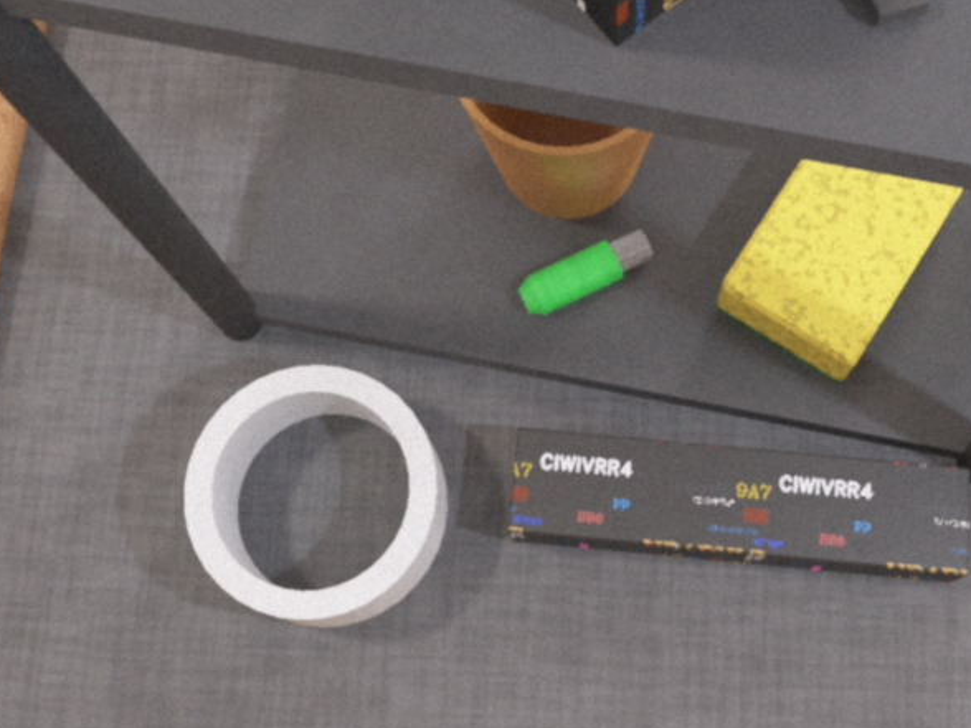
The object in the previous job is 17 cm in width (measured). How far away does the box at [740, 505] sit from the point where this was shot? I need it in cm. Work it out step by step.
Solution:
Real size ~ 4.3 cm
Edge pixels: (737, 561), (747, 449)
Apparent size = sqrt((747 - 737)**2 + (561 - 449)**2) = 112 px
Focal length ~ 1630 px
Distance = focal length * real size / apparent size = 1630 * 4.3 / 112 = 62.6 cm
